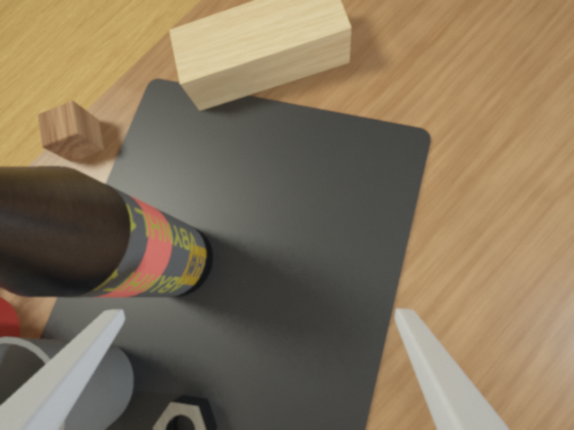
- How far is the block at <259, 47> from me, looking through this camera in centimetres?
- about 24.3 cm
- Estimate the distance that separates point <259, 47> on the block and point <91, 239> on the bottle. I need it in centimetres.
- about 18.4 cm
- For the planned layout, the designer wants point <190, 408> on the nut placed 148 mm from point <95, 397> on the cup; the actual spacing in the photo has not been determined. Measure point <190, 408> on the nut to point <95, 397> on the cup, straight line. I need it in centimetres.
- about 5.5 cm
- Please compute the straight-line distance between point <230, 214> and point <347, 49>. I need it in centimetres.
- about 15.6 cm
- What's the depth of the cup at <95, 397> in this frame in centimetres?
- about 18.7 cm
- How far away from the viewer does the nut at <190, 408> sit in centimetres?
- about 20.9 cm
